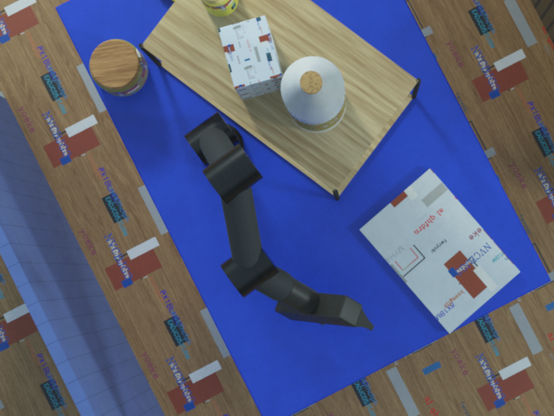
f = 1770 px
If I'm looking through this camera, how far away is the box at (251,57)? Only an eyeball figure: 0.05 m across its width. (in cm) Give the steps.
Physical size ≈ 7.0 cm
Edge pixels: (228, 64), (276, 51)
Size in the image = √((276 − 228)² + (64 − 51)²) = 50 px
Depth = focal length × physical size ÷ size in the image = 1770 × 7.0 ÷ 50 = 247.8 cm
